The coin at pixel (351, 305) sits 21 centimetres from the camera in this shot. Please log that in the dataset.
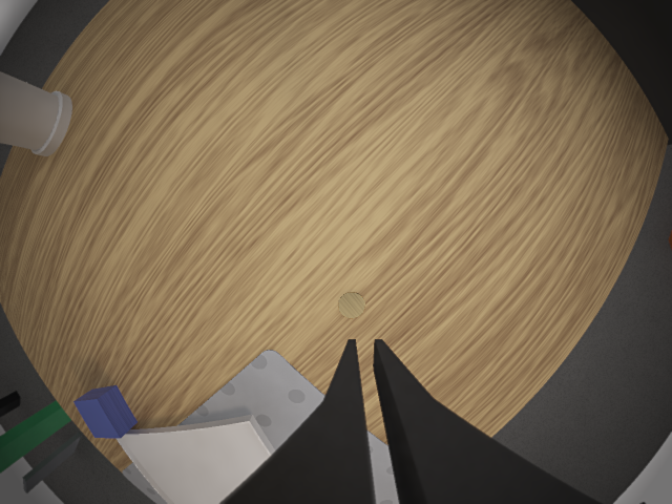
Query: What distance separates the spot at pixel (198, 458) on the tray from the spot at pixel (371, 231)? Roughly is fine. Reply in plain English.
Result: I get 29 centimetres.
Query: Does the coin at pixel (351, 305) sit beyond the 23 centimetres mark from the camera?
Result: No.
